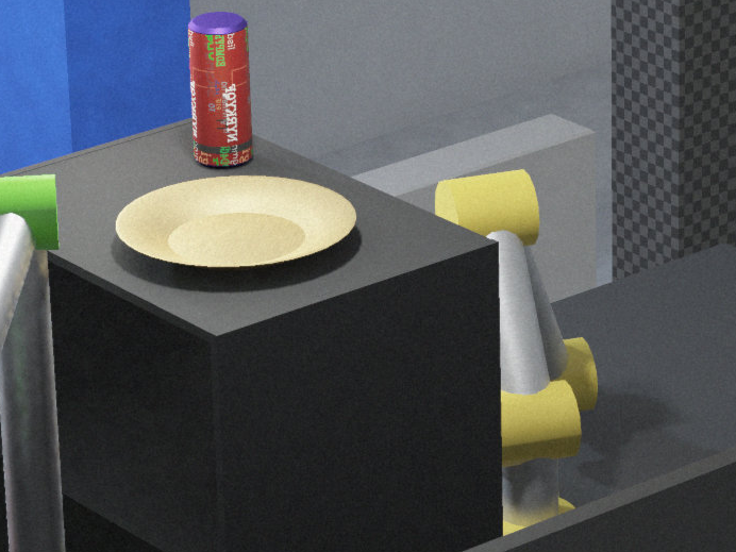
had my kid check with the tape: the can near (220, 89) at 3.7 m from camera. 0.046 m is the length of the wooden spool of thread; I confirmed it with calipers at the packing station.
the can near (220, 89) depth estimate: 3.7 m
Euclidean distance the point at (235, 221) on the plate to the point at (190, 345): 0.3 m
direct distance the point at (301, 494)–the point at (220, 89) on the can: 0.4 m
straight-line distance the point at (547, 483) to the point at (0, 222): 0.8 m
